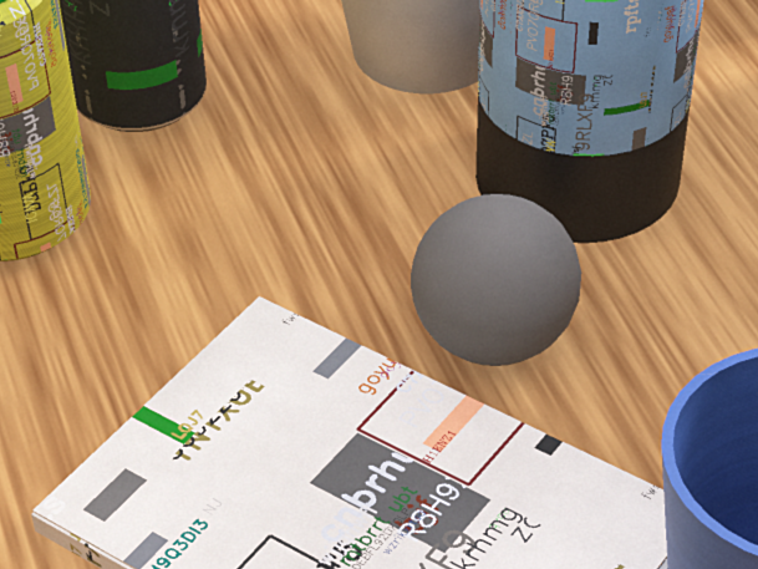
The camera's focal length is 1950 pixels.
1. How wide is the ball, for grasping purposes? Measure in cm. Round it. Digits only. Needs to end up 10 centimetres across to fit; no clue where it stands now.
6
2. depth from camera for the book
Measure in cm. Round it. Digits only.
60
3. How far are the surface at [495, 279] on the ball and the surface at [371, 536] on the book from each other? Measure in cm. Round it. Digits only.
9
